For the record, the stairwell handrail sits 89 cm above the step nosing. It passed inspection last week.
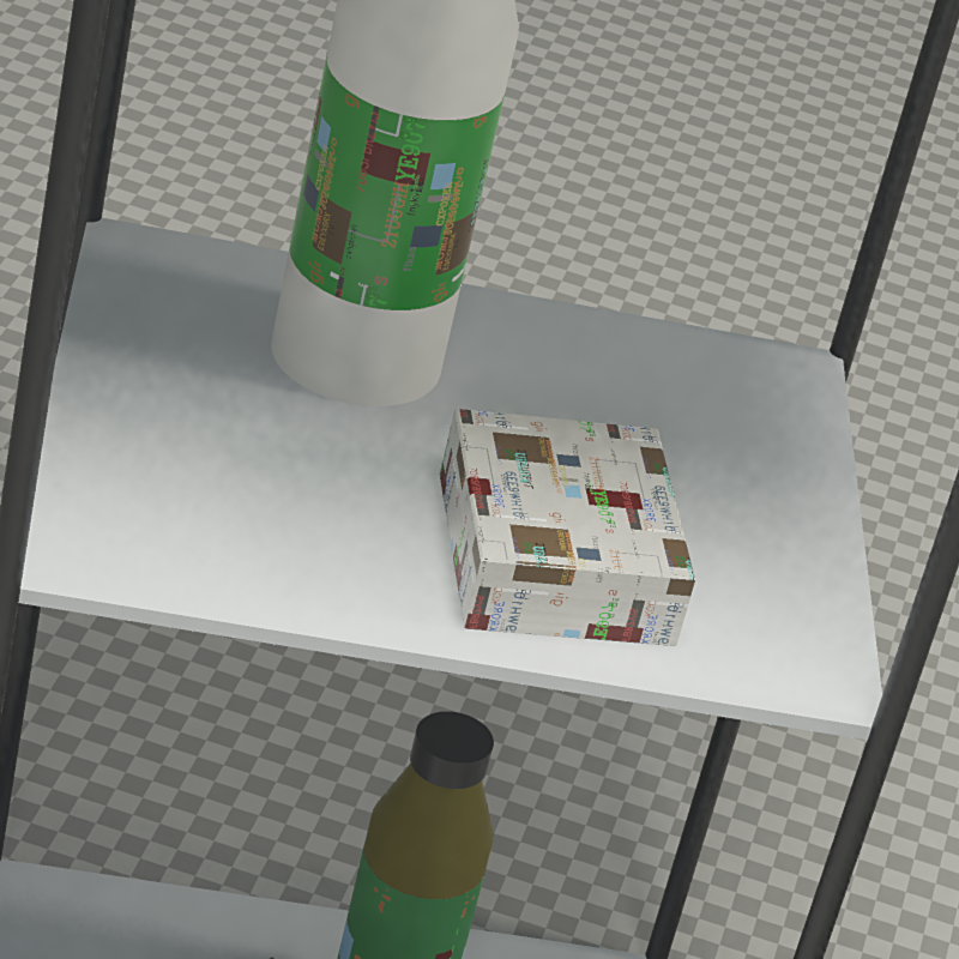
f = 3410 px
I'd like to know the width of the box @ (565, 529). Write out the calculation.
Depth ≈ 110.8 cm
Edges: (446, 517), (683, 537)
Size in pixels = sqrt((683 - 446)^2 + (537 - 517)^2) = 238 px
Physical size = depth * size in pixels / focal length = 110.8 * 238 / 3410 = 7.7 cm
